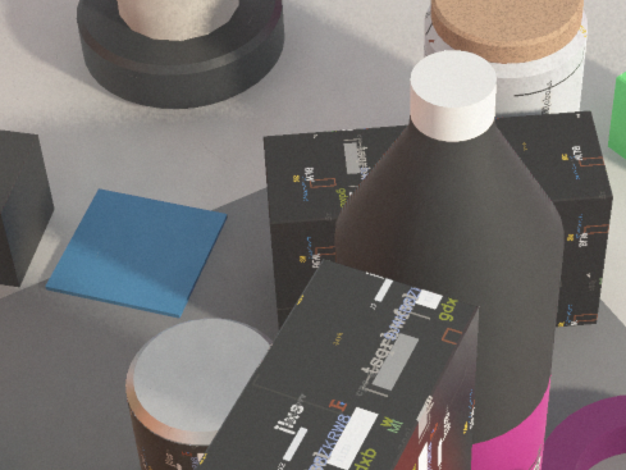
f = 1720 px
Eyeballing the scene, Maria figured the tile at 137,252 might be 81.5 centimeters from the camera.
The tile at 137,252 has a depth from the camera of 97.8 centimeters.
